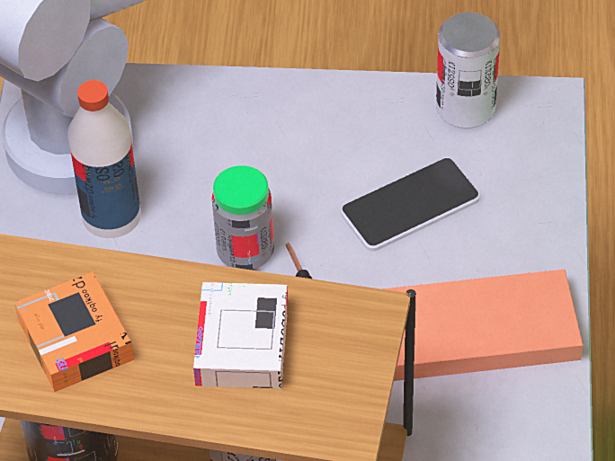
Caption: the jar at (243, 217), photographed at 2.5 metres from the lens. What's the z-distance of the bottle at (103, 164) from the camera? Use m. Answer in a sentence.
The bottle at (103, 164) has a depth from the camera of 2.5 metres.
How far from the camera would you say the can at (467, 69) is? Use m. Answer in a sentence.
The distance between the lens and the can at (467, 69) is 2.6 metres.
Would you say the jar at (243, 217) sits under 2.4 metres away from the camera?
no
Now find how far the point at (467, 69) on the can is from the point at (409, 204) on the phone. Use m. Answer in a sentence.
Measured point to point, the point at (409, 204) on the phone and the point at (467, 69) on the can are 0.2 metres apart.
